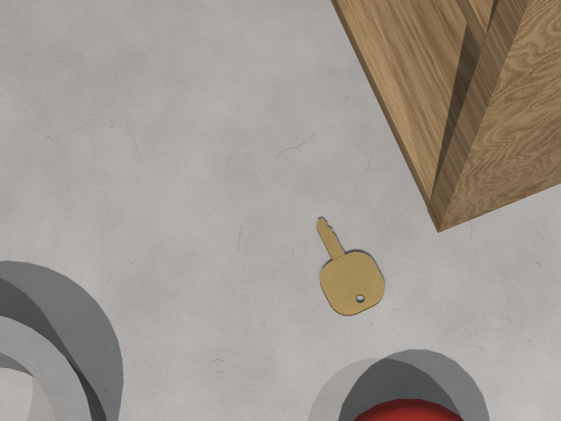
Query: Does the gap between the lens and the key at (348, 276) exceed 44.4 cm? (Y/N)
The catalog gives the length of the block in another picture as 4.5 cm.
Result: Y.
